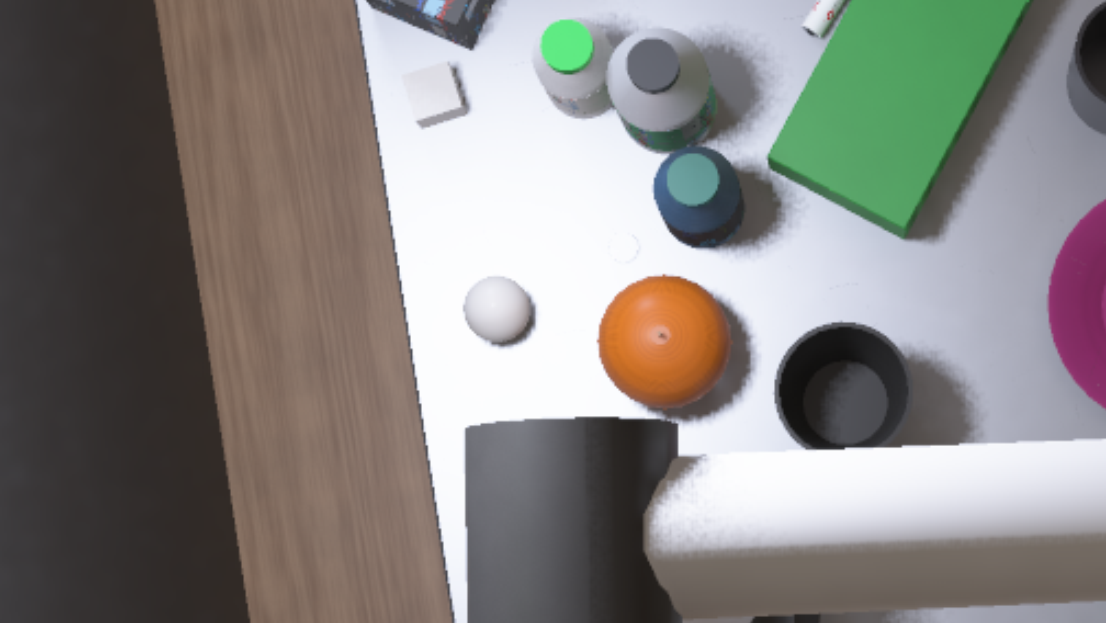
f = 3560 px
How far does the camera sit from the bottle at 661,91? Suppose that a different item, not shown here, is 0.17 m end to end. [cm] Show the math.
Physical size ≈ 5.6 cm
Edges: (616, 105), (707, 74)
Size in pixels = √((707 - 616)² + (105 - 74)²) = 96 px
Depth = focal length × physical size / size in pixels = 3560 × 5.6 / 96 = 207.7 cm
